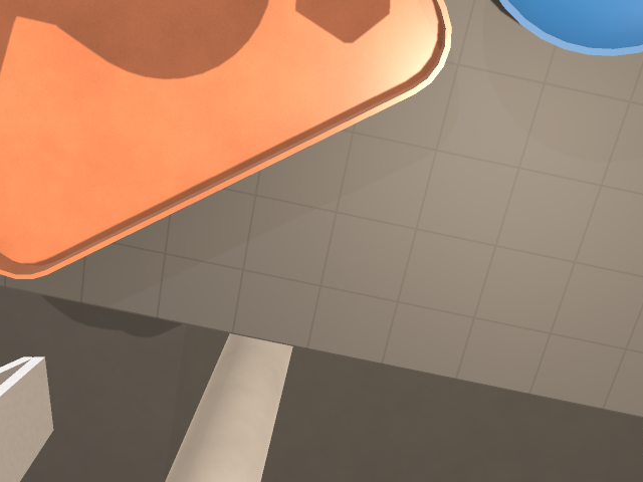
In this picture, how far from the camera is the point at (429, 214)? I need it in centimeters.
36
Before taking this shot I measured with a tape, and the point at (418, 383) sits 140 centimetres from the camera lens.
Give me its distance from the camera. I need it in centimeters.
140
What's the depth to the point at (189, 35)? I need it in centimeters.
33
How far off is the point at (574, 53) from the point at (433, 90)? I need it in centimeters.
7
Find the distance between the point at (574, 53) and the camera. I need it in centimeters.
32
